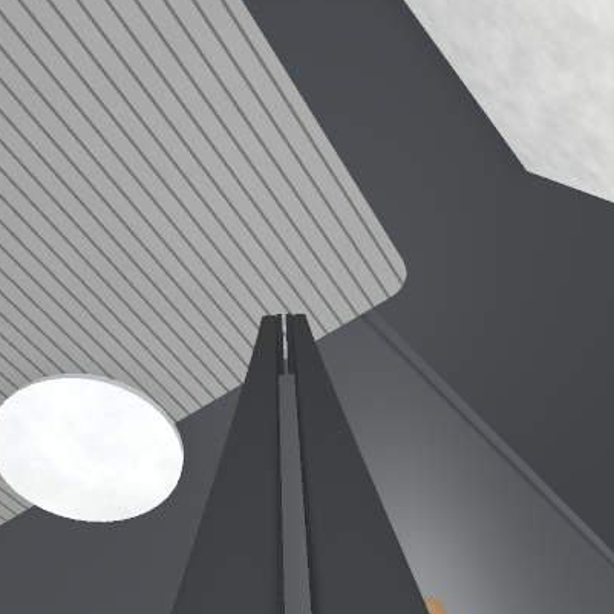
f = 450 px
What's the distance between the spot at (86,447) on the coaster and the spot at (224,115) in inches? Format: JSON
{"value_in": 7.4}
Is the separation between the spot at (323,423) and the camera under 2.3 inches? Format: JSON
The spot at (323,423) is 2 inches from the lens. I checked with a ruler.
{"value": true}
